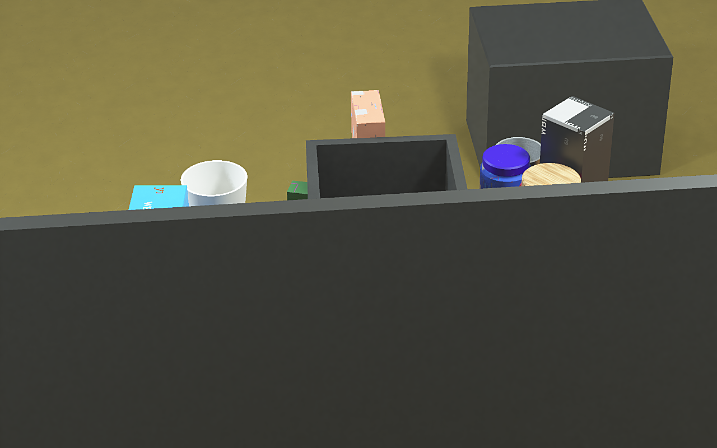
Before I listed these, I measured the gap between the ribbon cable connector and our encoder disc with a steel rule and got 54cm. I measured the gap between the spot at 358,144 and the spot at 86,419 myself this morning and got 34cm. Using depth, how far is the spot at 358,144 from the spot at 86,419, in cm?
34 centimetres
